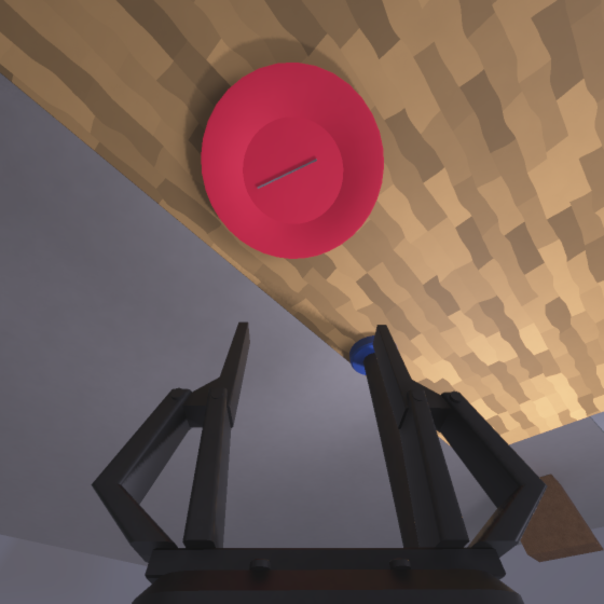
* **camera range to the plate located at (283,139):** 339 millimeters
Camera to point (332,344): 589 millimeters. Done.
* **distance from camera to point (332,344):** 589 millimeters
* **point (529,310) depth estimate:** 541 millimeters
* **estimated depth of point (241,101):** 338 millimeters
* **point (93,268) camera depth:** 1239 millimeters
